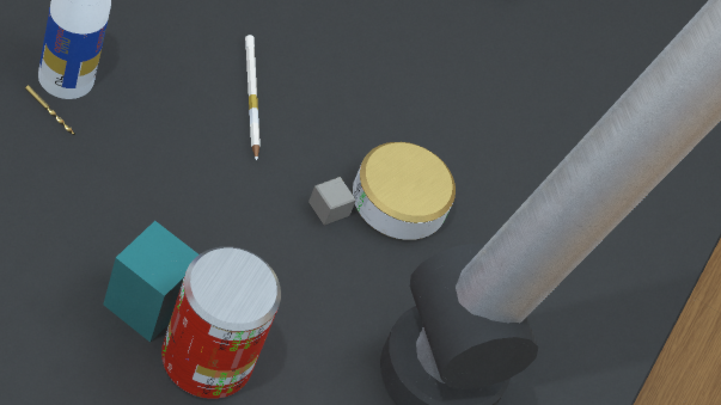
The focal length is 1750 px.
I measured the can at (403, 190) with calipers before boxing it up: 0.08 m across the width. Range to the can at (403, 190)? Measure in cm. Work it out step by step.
Actual size = 8.0 cm (from the question)
Edges: (358, 168), (447, 213)
Apparent size = √((447 - 358)² + (213 - 168)²) = 100 px
Distance = focal length × actual size / apparent size = 1750 × 8.0 / 100 = 140.0 cm
